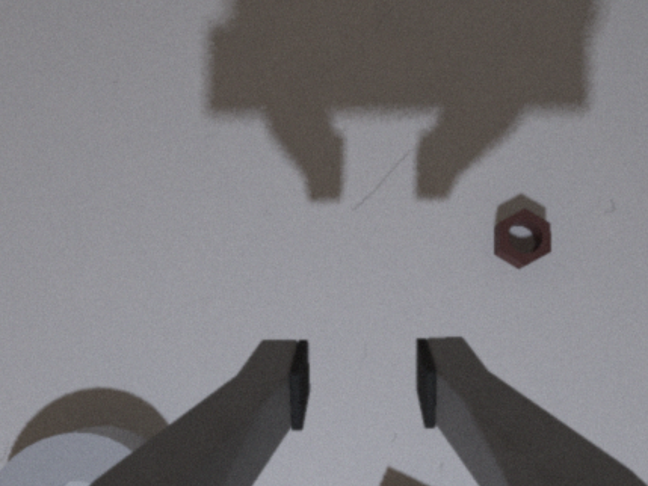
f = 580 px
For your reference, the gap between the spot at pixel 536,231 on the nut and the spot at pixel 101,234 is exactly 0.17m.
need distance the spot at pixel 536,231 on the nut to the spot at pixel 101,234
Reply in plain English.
Straight line: 0.17m.
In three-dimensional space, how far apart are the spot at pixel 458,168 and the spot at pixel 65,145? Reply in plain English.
I get 0.159m.
